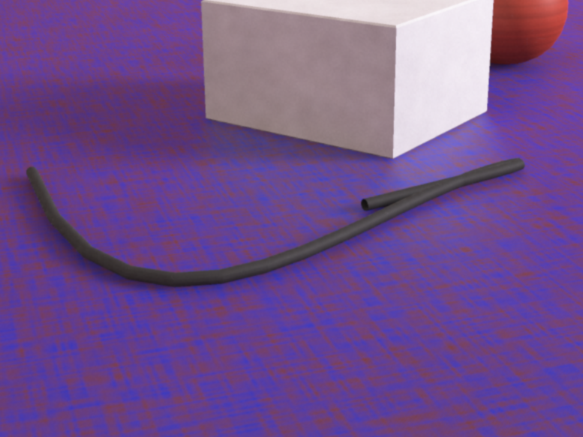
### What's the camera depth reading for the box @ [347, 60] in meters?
0.449 m

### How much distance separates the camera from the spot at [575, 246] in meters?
0.368 m

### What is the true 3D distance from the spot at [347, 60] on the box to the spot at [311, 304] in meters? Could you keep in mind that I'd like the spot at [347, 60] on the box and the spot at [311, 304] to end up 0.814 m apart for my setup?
0.149 m

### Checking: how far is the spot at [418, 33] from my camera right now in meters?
0.445 m

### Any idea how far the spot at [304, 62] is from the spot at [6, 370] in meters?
0.214 m

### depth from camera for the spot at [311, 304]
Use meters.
0.33 m

